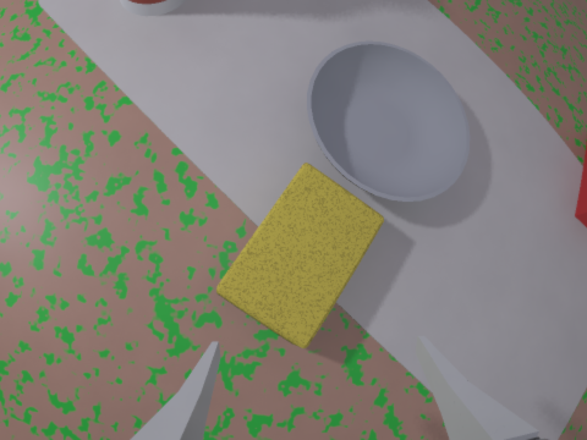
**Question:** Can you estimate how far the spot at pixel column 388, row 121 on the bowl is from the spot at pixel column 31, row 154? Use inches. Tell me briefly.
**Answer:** 10.5 inches

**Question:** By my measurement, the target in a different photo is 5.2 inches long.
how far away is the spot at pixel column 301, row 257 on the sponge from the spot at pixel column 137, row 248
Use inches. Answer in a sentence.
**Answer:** It comes to 4.2 inches.

